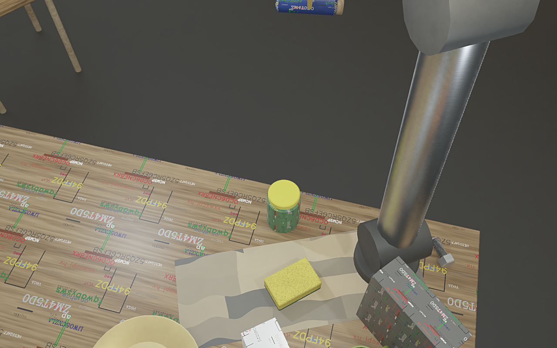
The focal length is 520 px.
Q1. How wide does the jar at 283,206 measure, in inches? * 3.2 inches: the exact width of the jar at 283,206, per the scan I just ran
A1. 3.2 inches

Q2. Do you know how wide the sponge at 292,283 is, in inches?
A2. 3.3 inches

